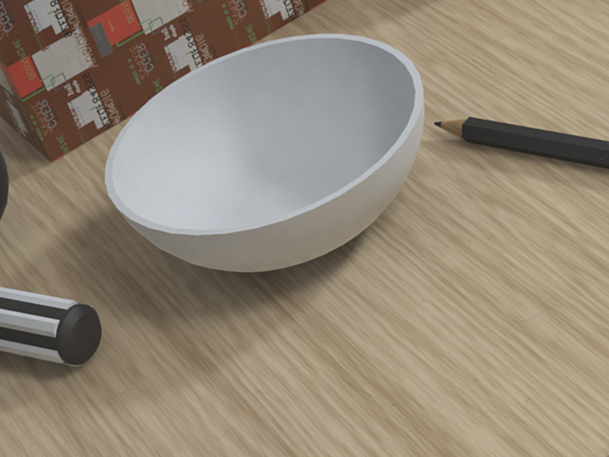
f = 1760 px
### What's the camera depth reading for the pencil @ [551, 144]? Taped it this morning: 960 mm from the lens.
960 mm

